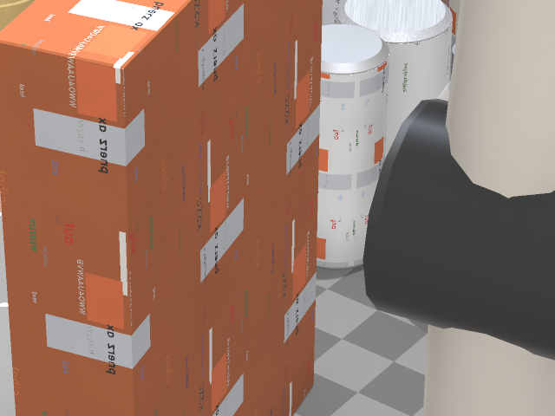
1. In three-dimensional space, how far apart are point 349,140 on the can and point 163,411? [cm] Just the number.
28.7
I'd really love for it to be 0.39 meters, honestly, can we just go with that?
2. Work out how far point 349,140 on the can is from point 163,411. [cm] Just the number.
28.7
